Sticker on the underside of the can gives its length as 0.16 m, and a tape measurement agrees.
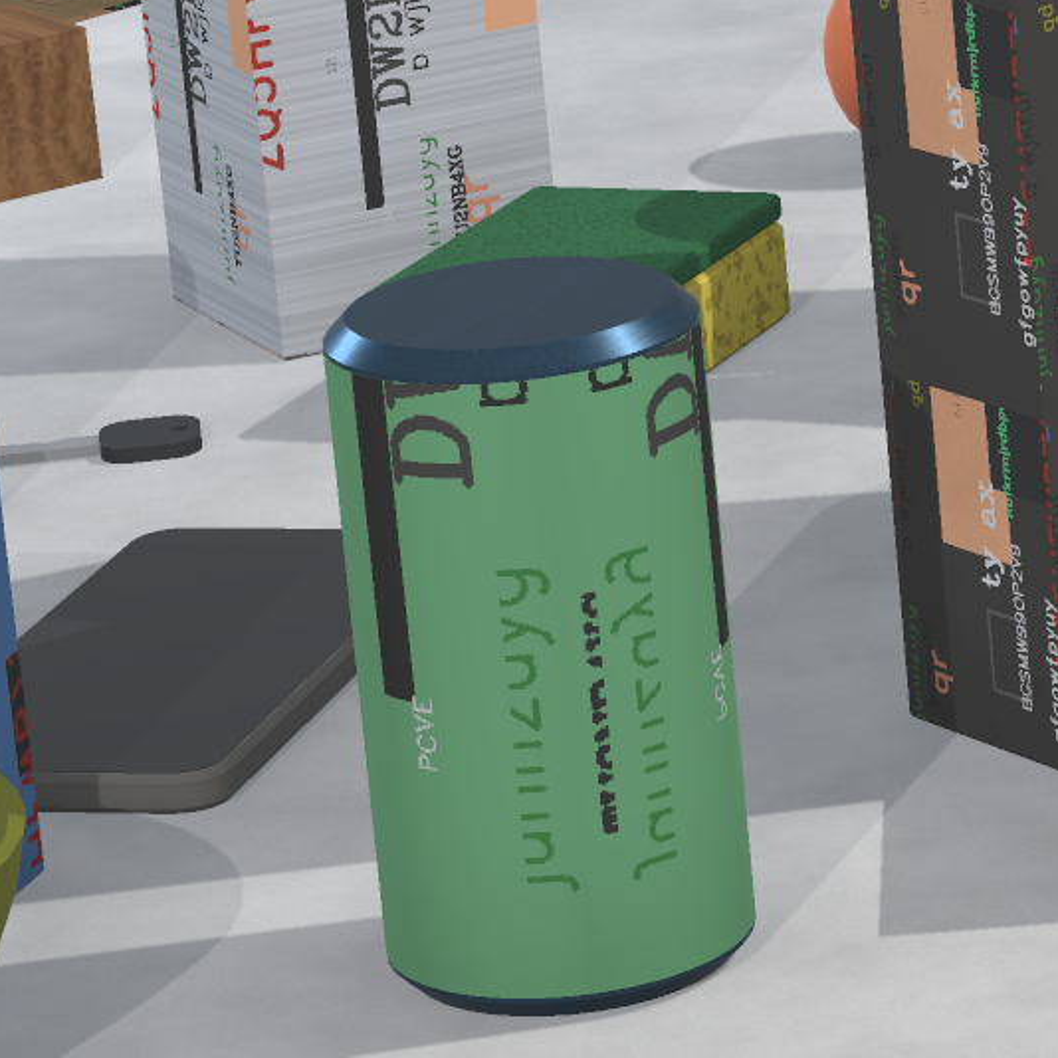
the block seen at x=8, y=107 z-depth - 2.22 m
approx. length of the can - 0.16 m
